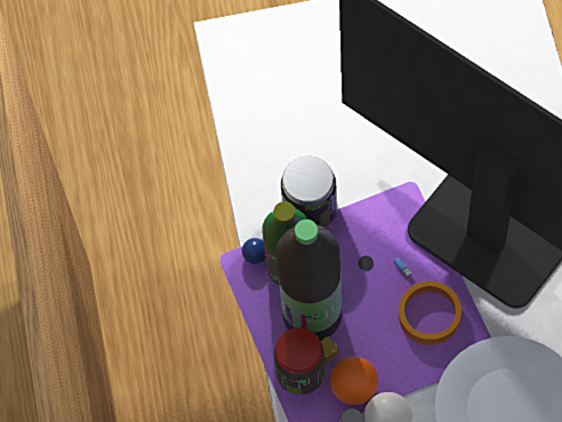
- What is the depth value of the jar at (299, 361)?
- Approx. 2.63 meters
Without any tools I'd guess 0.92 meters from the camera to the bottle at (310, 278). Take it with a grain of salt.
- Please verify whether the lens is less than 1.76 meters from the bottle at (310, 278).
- No
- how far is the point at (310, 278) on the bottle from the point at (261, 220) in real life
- Approx. 0.32 meters
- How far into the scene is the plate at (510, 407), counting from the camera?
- Approx. 2.69 meters
